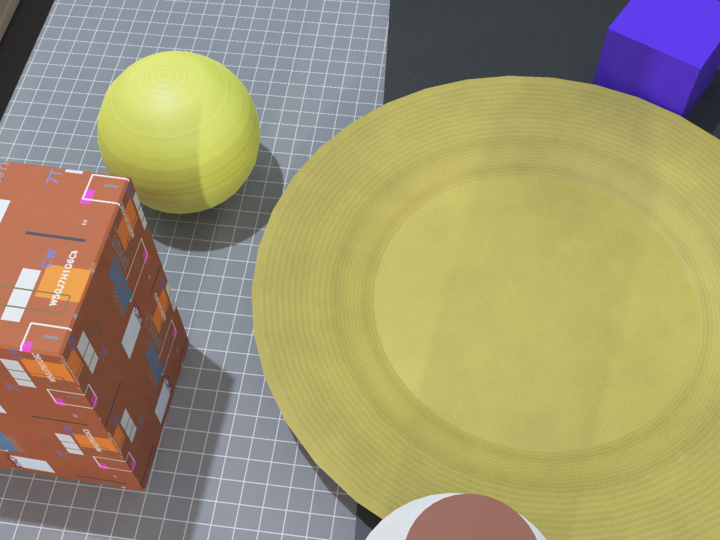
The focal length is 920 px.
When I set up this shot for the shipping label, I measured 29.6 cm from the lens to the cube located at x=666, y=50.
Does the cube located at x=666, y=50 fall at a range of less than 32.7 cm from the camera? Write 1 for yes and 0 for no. 1
